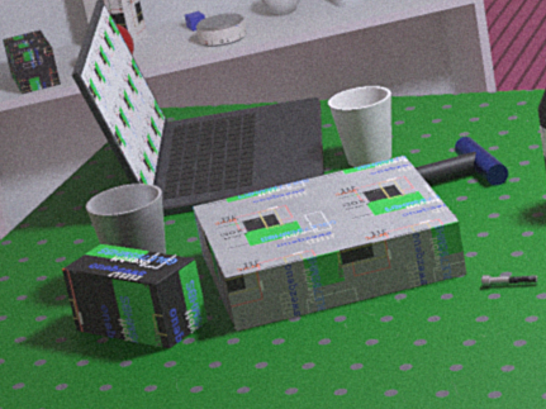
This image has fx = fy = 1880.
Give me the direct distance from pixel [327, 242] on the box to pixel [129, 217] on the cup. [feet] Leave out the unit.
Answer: 0.8
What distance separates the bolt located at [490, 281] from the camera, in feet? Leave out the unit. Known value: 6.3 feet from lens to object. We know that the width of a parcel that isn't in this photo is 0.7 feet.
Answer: 6.3
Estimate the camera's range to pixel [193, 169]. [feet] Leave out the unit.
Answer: 7.7
